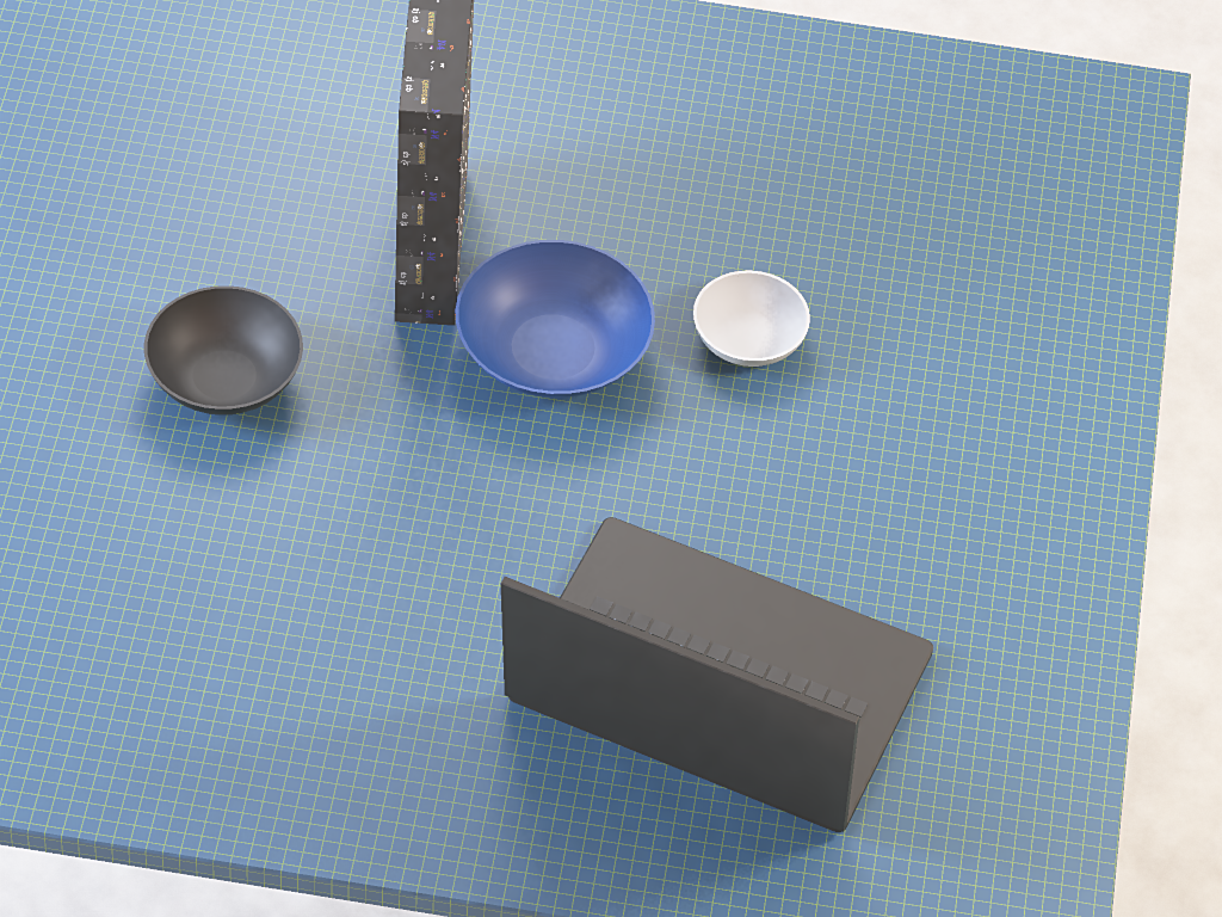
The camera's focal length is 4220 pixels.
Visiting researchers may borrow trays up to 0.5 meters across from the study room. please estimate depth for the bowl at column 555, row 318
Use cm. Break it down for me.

Physical span ~ 18.5 cm
Edges: (456, 318), (654, 318)
Span in the image = 654 - 456 = 198 px
Depth = focal length * physical span / span in the image = 4220 * 18.5 / 198 = 394.3 cm
